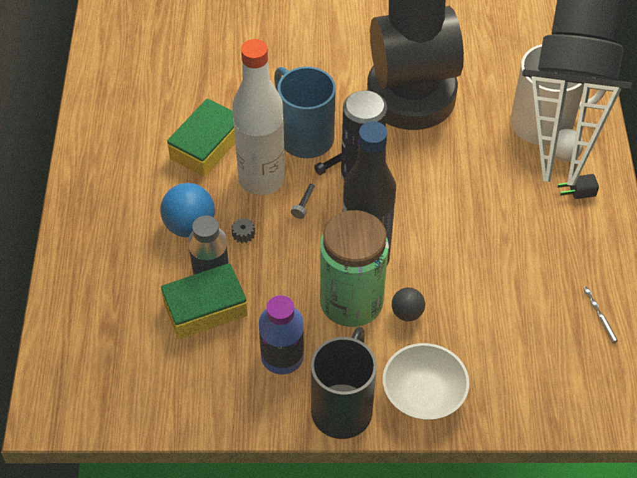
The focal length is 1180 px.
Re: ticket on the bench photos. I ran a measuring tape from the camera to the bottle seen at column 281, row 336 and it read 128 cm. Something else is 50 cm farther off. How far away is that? Going by the figure you gave, it's 178 cm.
